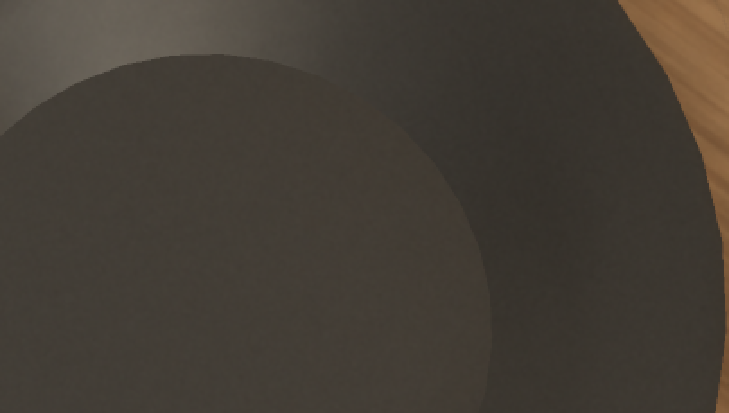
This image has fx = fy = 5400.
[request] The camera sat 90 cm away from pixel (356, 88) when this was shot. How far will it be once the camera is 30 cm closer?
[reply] That would be 60 cm.
